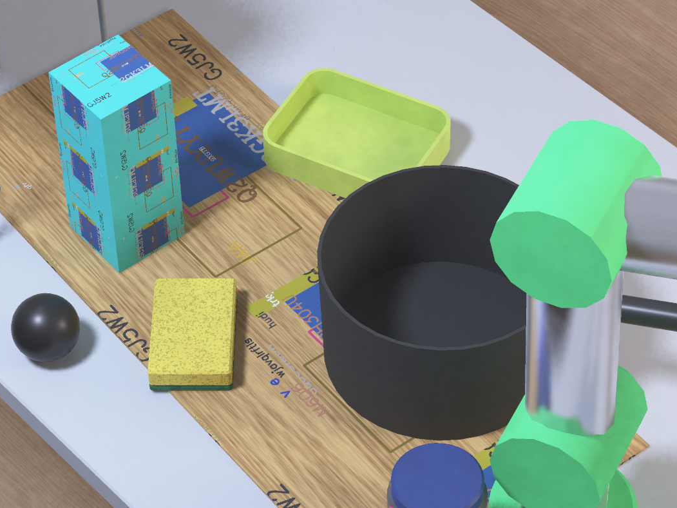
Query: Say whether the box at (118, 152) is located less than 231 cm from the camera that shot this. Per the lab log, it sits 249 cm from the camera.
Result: No
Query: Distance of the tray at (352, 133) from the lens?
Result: 274 cm from the camera.
